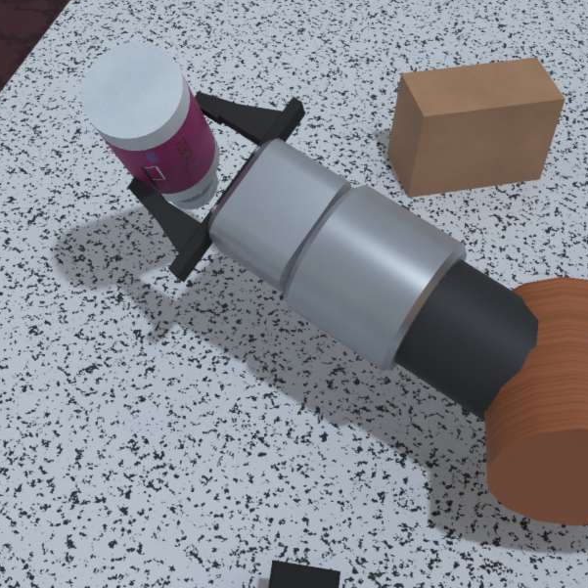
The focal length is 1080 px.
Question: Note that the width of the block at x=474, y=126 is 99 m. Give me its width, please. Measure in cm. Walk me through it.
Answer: 99 m can't be right, so I'll go by the picture.
Distance ≈ 65.0 cm
Edges: (390, 137), (558, 117)
Size in pixels = √((558 - 390)² + (137 - 117)²) = 169 px
Real size = distance · size in pixels / focal length = 65.0 · 169 / 1080 = 10.2 cm
